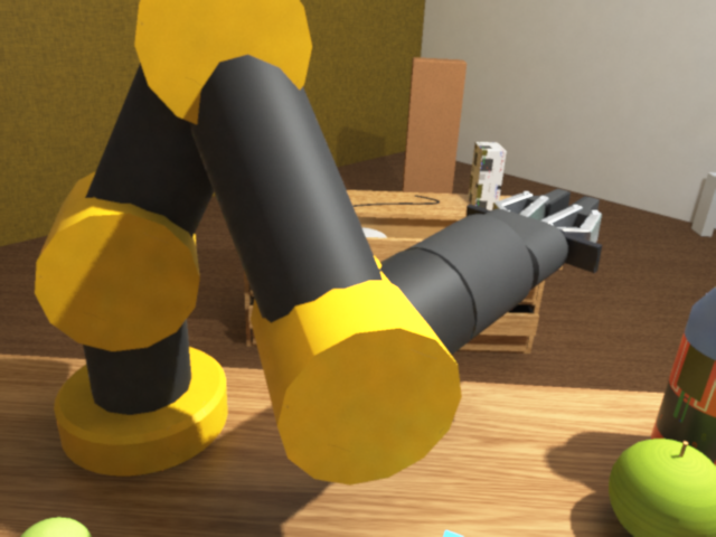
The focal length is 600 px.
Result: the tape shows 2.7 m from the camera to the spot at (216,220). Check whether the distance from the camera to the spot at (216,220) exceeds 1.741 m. Yes
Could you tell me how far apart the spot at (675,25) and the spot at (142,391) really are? 3.104 m
